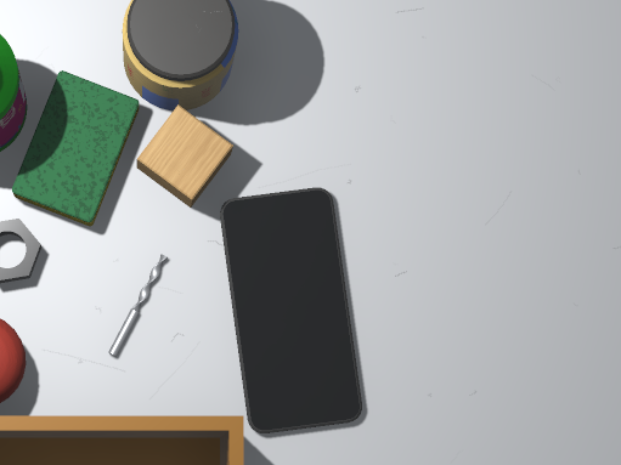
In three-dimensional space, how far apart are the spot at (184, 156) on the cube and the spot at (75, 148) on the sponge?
I get 0.07 metres.

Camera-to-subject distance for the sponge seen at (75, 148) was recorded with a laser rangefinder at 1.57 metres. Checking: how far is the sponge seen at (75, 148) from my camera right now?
That's 1.57 metres.

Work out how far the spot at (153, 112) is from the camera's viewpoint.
The camera is 1.6 metres from the spot at (153, 112).

